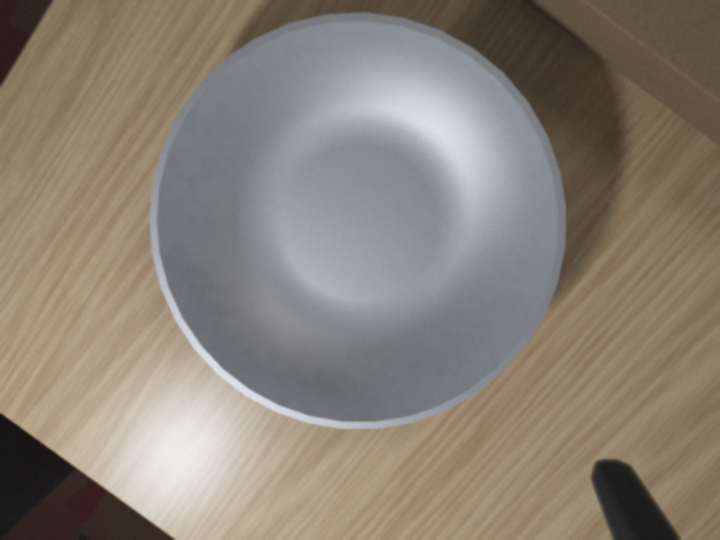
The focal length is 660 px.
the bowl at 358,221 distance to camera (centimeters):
28.7
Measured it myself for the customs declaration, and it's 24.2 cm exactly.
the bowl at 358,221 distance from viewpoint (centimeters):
24.2
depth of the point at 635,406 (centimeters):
25
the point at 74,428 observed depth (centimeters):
26.9
